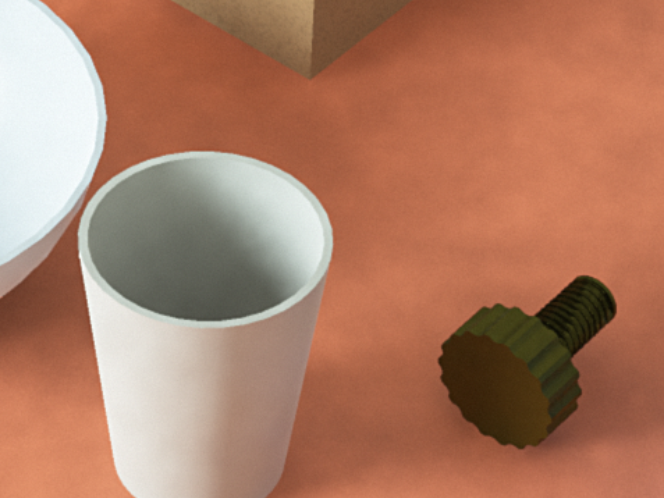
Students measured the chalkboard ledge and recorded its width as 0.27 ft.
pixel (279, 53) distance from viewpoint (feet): 6
